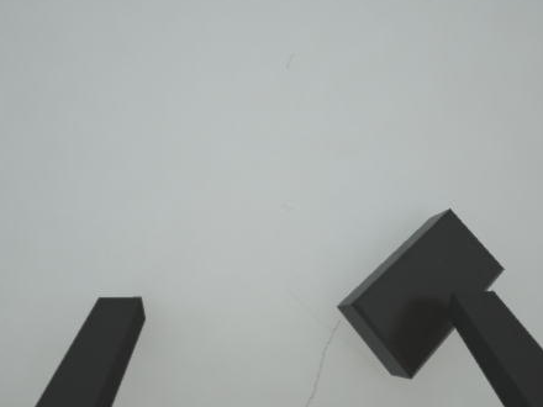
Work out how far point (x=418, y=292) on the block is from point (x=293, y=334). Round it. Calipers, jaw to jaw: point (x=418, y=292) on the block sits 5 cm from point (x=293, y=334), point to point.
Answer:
5 cm
